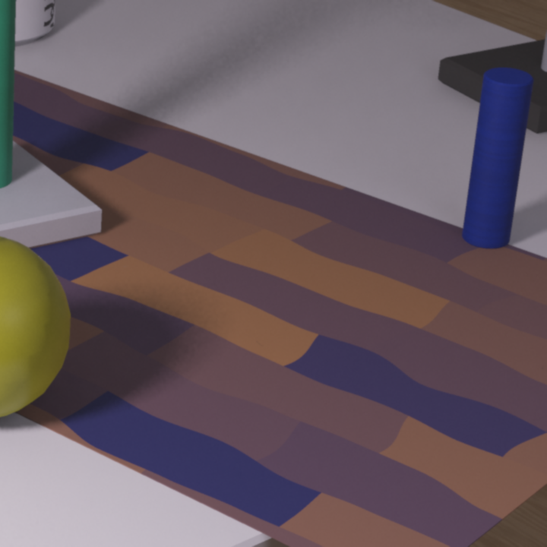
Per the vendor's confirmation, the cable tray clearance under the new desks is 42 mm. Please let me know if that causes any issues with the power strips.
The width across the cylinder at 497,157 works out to 22 mm.
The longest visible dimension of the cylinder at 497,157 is 82 mm.
